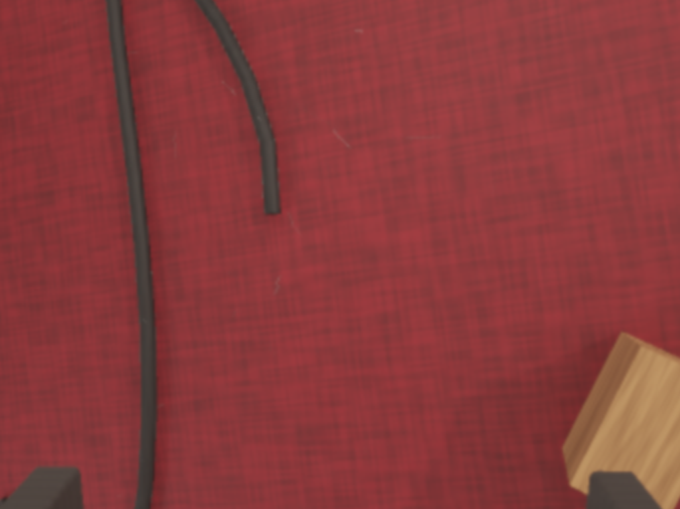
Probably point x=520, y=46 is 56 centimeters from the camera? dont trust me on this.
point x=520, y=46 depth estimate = 21 centimeters
